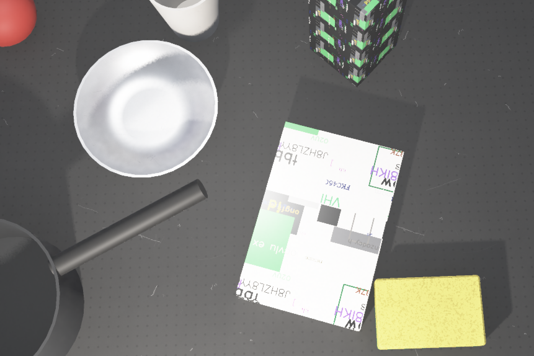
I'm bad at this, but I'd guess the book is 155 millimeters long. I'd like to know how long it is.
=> approx. 200 millimeters
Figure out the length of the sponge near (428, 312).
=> approx. 112 millimeters
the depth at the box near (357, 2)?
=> approx. 762 millimeters
